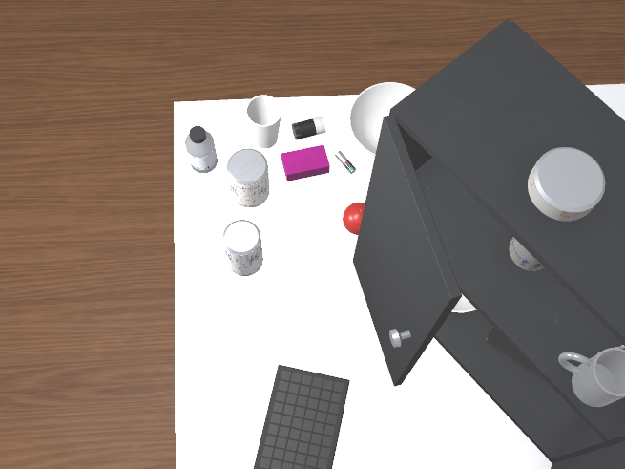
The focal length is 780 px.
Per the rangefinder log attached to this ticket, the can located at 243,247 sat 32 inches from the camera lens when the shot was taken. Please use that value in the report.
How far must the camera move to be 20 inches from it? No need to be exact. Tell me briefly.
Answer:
That comes to 12 inches.
